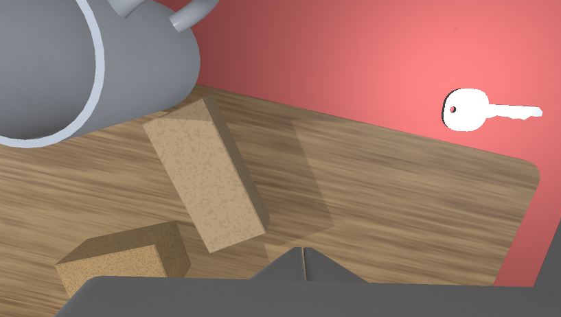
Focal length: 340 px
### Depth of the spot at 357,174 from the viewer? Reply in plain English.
224 millimeters.

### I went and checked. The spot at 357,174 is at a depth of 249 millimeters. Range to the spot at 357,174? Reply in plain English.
The stated value is 249 millimeters.

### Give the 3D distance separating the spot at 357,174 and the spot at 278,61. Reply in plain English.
I get 98 millimeters.

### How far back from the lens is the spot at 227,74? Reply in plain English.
The camera is 238 millimeters from the spot at 227,74.

